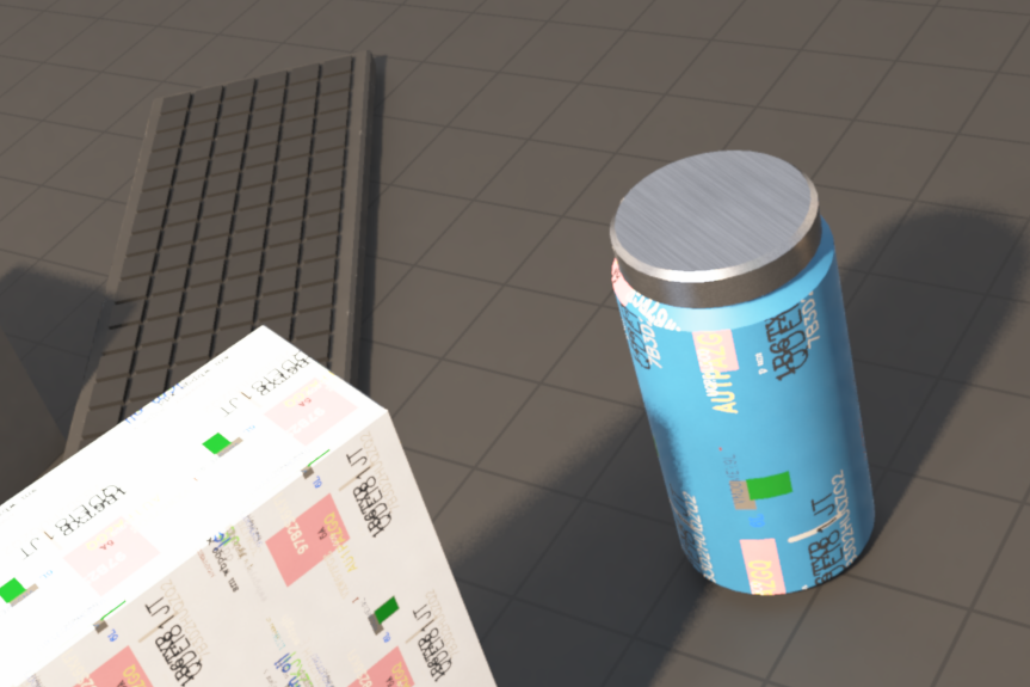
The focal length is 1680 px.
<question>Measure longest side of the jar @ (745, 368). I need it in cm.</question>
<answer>Probably 15.9 cm.</answer>
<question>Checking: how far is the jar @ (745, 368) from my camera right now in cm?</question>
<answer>I'd say 53.2 cm.</answer>
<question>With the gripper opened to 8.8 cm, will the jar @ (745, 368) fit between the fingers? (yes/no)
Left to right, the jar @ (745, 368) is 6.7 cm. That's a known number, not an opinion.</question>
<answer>yes</answer>
